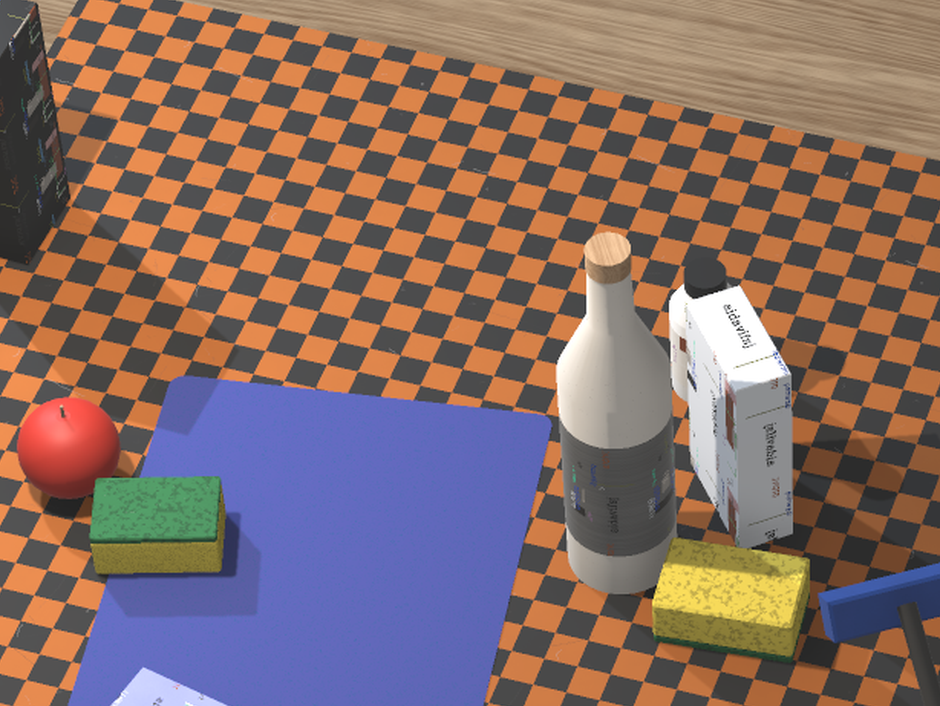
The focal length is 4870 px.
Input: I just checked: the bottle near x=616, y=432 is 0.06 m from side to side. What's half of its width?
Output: 0.03 m
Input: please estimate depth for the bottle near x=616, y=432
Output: 2.57 m
